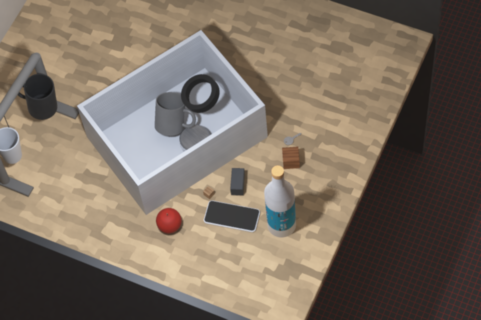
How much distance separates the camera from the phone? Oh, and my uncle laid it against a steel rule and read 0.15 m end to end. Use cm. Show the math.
True size ≈ 15.0 cm, as given
Edges: (206, 211), (257, 221)
Apparent size = √((257 − 206)² + (221 − 211)²) = 52 px
Focal length ≈ 1350 px
Distance from the camera = focal length × true size ÷ apparent size = 1350 × 15.0 ÷ 52 = 389.4 cm
